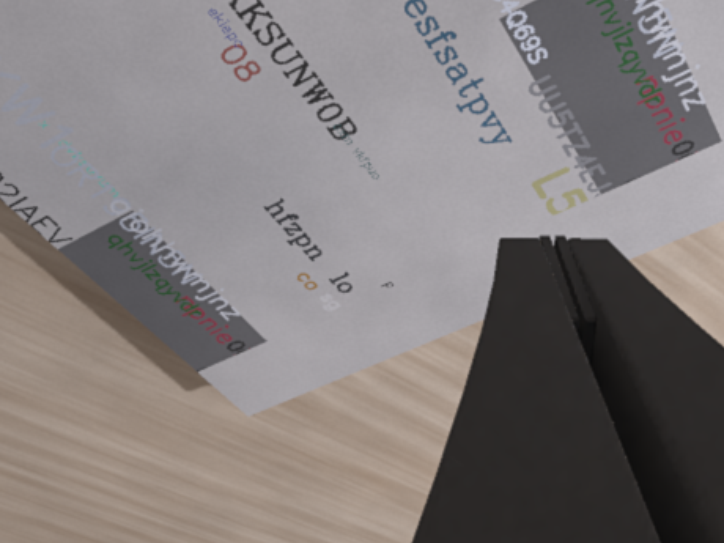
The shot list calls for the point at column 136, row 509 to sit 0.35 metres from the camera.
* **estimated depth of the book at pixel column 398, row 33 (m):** 0.19
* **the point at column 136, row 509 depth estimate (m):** 0.32
